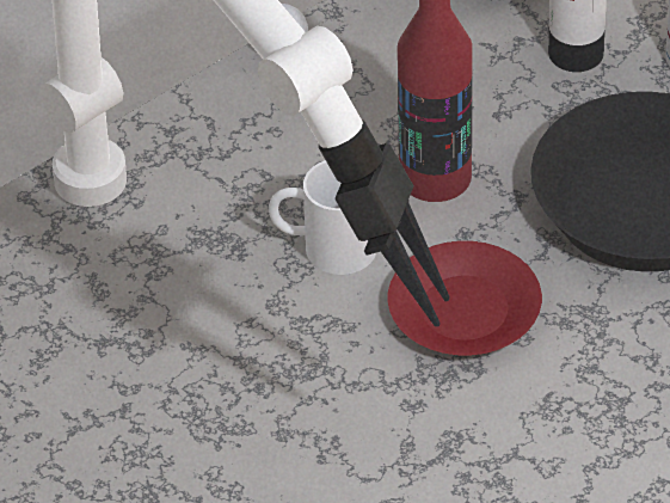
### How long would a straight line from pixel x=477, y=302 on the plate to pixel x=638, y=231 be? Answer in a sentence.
I get 19 centimetres.

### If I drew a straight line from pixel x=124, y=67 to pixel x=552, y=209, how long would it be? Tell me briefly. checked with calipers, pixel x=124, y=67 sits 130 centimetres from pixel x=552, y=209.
130 centimetres, as you mentioned.

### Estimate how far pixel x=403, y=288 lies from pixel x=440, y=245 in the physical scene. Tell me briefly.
7 centimetres

